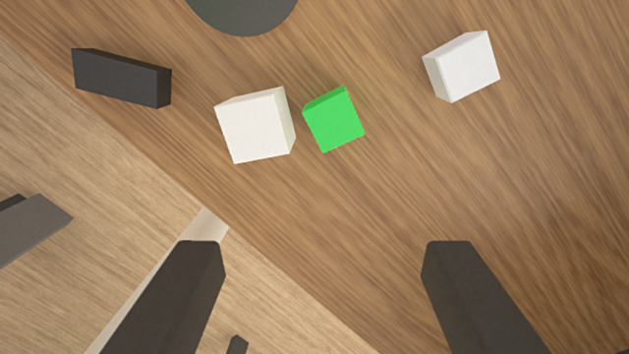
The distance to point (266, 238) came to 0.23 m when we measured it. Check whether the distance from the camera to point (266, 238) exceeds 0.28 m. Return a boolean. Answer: false
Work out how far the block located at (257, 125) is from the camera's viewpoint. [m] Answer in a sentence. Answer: Measured from the camera, the block located at (257, 125) is 0.15 m away.
